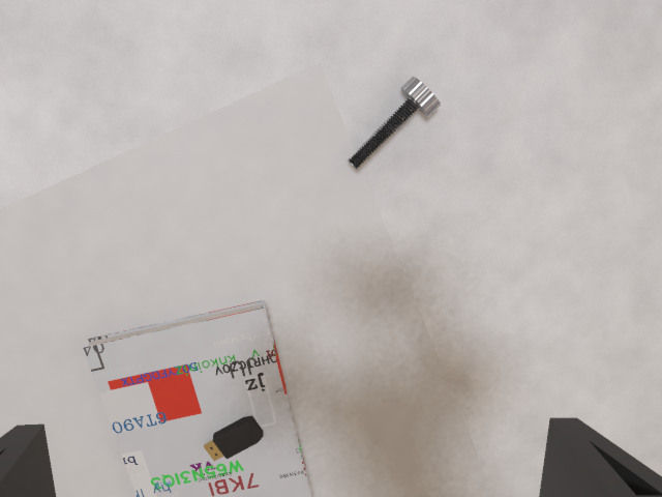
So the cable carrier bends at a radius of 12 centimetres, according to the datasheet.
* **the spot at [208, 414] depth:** 42 centimetres
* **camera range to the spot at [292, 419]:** 43 centimetres
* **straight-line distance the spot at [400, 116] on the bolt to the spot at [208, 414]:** 24 centimetres
